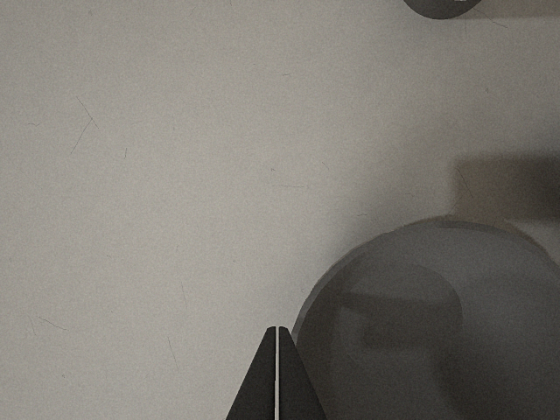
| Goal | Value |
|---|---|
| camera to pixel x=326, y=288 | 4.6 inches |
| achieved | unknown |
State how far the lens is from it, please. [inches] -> It's 5.1 inches away.
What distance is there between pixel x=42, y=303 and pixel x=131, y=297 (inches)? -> I'd say 2 inches.
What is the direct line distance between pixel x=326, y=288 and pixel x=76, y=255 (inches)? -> 5.4 inches or so.
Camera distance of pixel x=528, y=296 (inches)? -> 4.9 inches, roughly.
